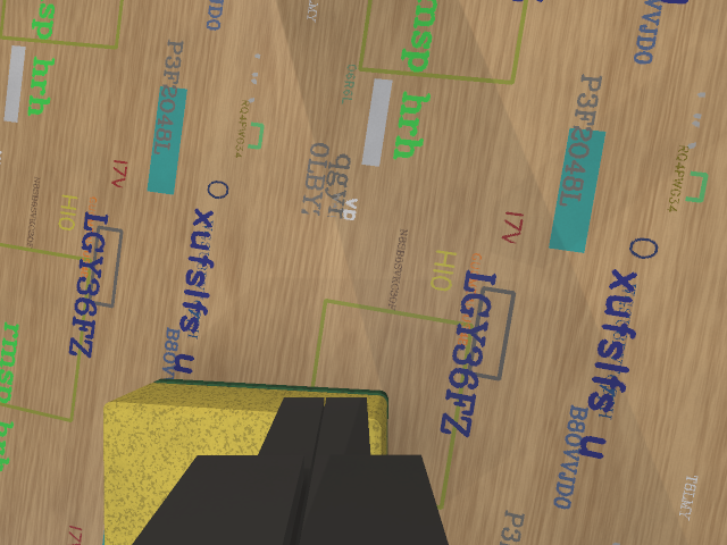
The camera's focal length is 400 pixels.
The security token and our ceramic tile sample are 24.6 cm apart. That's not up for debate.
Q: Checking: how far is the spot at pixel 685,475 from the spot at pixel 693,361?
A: 4.7 cm
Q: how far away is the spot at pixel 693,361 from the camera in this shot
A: 16.1 cm
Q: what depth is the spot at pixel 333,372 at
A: 18.3 cm
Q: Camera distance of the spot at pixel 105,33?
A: 19.4 cm
